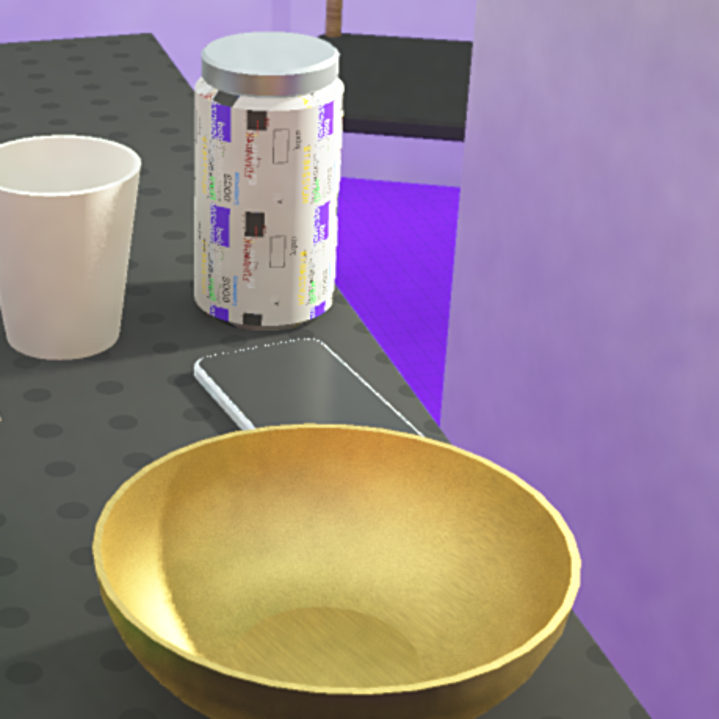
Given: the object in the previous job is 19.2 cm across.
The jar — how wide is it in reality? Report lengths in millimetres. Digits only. 77
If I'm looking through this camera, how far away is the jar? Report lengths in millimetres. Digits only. 880
